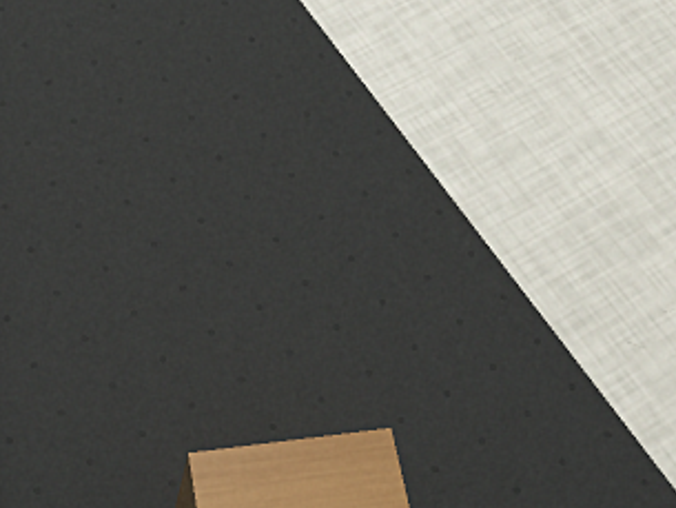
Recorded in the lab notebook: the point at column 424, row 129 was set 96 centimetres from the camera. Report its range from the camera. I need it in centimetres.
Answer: 96 centimetres
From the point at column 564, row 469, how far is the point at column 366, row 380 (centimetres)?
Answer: 3.5 centimetres
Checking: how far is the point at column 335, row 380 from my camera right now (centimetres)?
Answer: 18.7 centimetres
